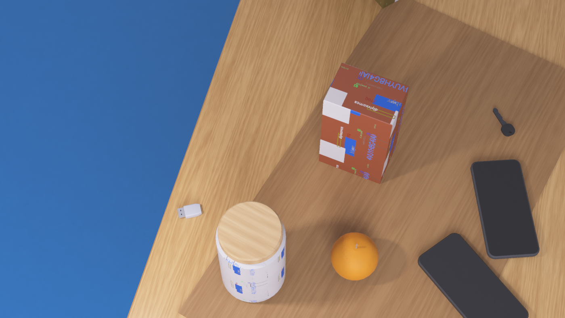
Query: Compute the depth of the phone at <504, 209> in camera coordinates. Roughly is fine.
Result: 125 centimeters
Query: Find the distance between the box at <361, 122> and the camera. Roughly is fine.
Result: 115 centimeters
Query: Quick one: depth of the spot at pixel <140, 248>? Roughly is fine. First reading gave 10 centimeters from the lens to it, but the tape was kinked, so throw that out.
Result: 204 centimeters
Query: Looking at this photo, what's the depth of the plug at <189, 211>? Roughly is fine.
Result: 125 centimeters
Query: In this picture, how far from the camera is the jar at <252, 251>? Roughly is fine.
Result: 107 centimeters
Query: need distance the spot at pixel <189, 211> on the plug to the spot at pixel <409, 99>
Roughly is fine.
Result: 37 centimeters
